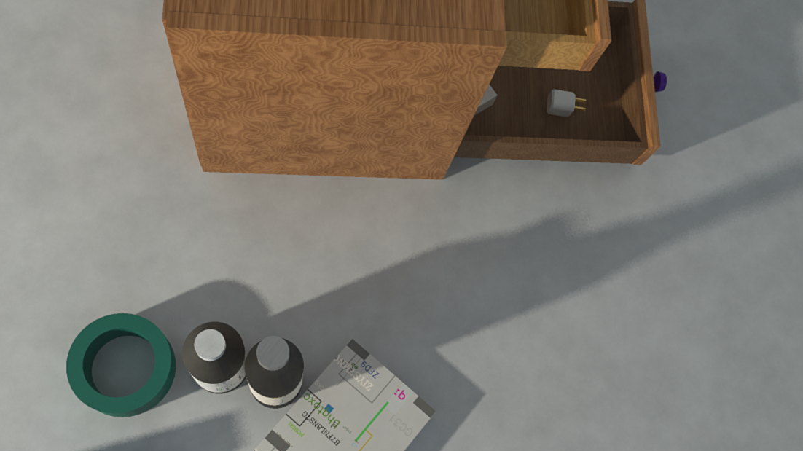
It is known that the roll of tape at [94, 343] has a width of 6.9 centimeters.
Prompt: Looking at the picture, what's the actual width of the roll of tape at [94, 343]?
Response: 6.9 centimeters

